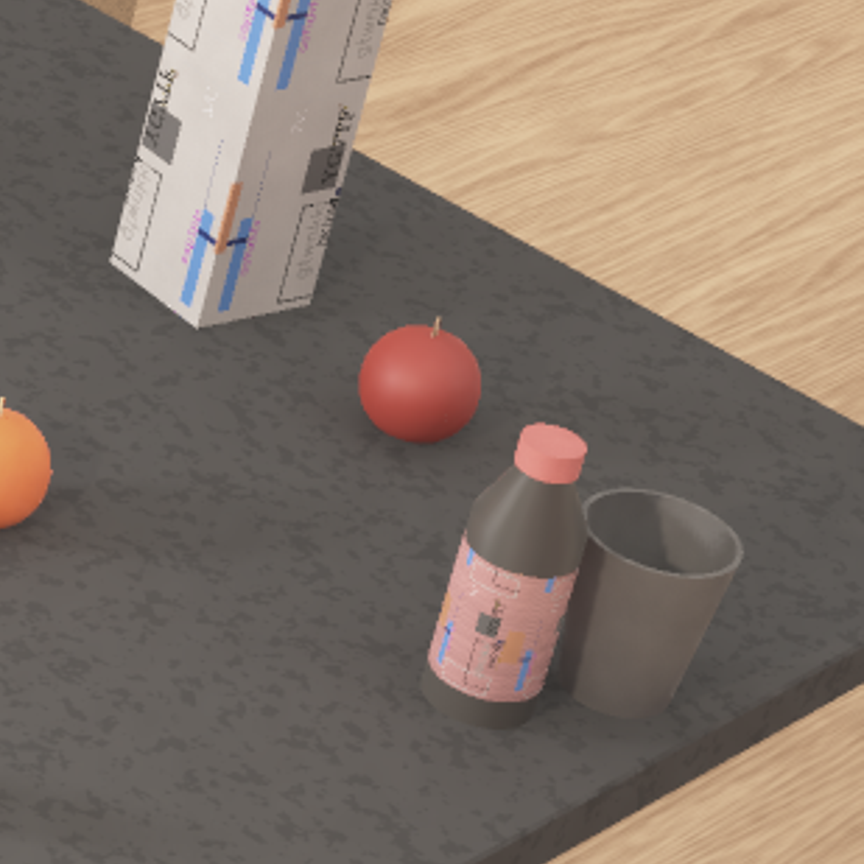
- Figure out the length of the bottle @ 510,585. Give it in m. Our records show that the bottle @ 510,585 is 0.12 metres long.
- 0.12 metres
